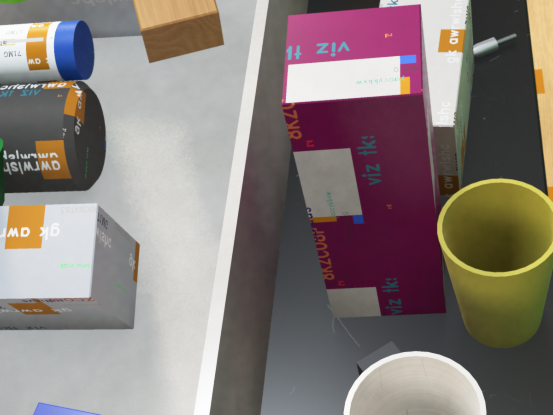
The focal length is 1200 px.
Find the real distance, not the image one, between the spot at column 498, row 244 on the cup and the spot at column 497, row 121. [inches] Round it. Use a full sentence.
The segment joining the spot at column 498, row 244 on the cup and the spot at column 497, row 121 has a length of 6 in.
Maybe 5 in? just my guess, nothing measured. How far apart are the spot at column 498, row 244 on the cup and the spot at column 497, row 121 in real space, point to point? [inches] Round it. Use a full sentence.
Between the spot at column 498, row 244 on the cup and the spot at column 497, row 121, the distance is 6 in.
